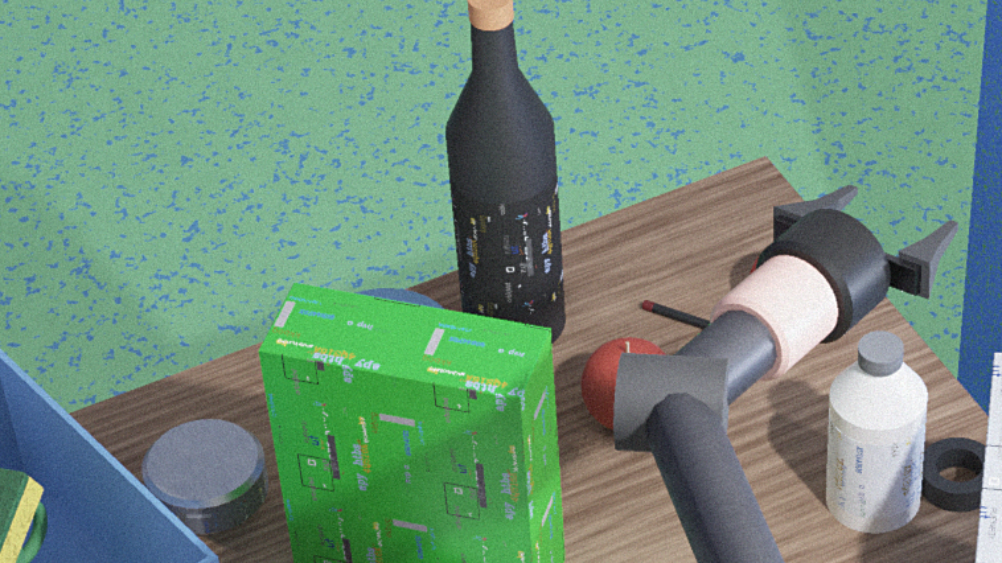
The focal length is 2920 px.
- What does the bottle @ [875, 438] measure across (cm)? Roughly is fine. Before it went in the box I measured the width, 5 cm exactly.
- 5 cm.
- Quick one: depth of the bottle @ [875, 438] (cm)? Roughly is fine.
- 153 cm.
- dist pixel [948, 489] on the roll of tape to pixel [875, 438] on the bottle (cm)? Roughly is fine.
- 8 cm.
